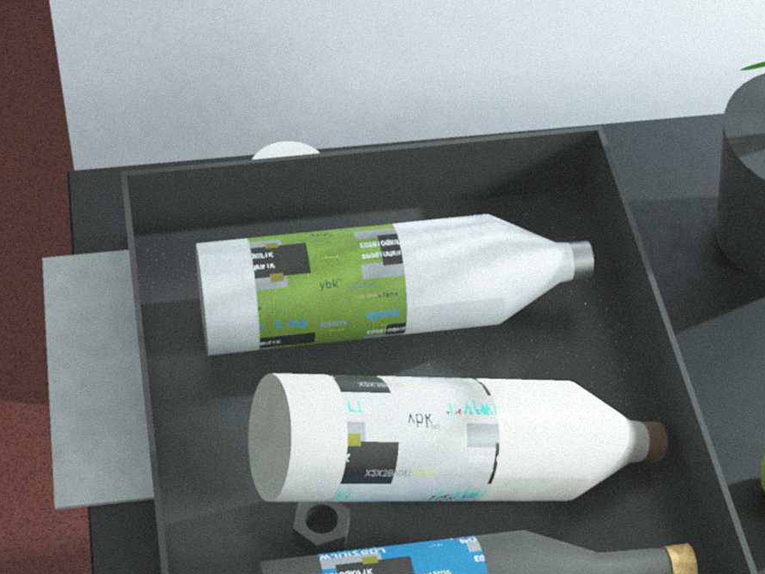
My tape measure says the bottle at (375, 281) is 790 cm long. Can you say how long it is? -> 790 cm can't be right. It looks like about 31.5 cm.
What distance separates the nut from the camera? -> Around 117.5 cm.
